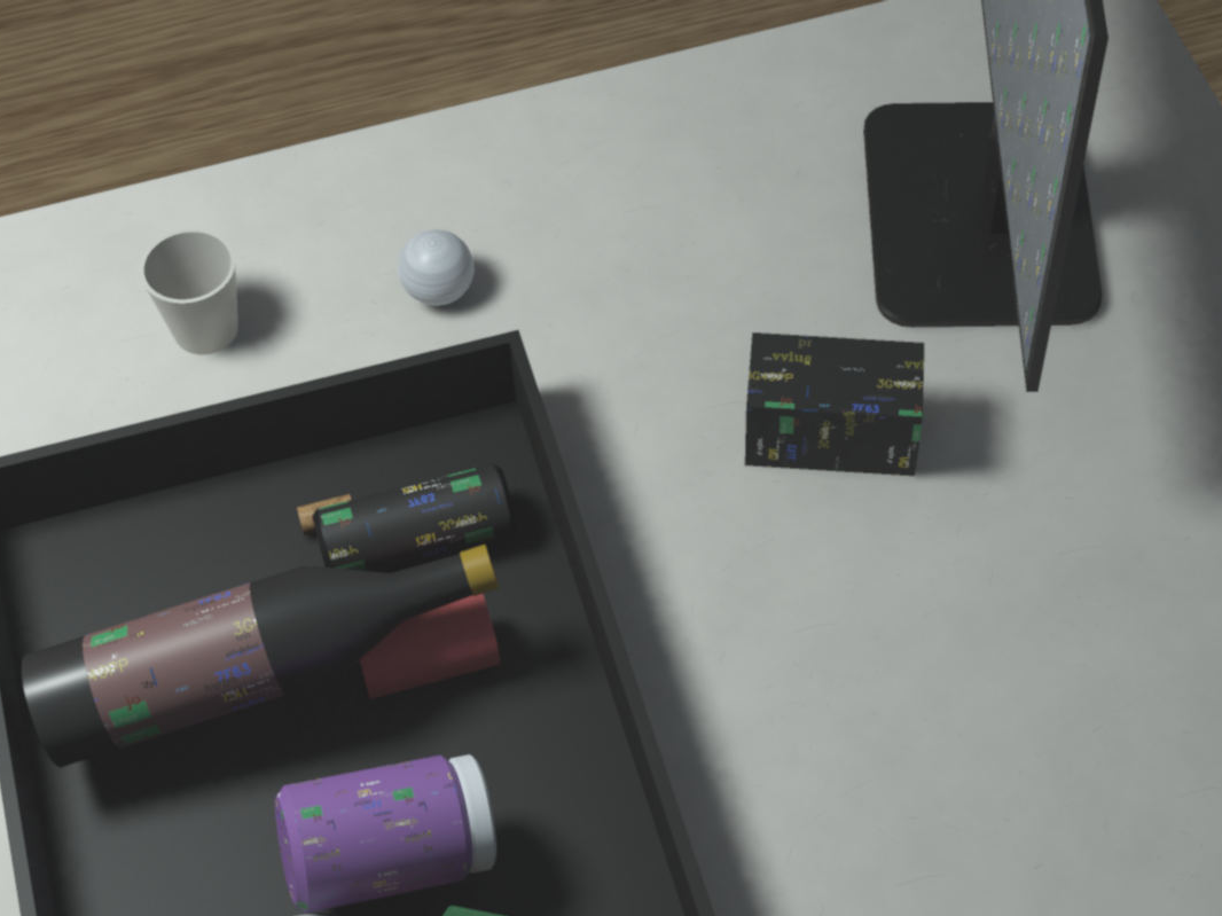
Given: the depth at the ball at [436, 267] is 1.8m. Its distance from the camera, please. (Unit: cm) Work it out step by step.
Distance = 180.0 cm (as stated)
No estimate is needed, so the answer is 180.0 cm.
